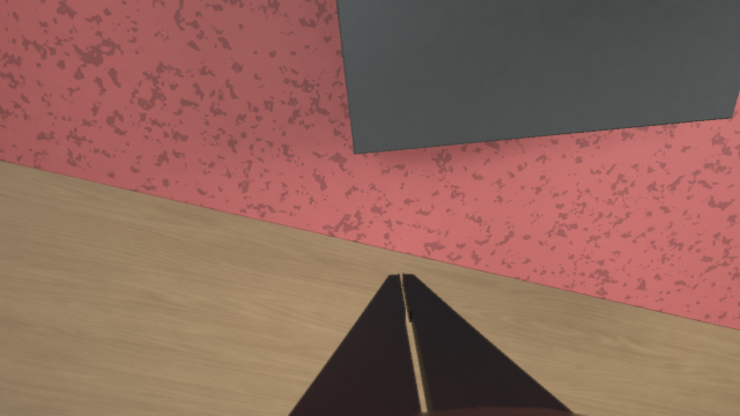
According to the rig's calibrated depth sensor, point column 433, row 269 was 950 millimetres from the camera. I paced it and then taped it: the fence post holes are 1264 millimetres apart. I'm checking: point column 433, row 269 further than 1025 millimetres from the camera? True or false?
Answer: False
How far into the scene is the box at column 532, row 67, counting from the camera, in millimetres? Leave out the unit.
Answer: 122
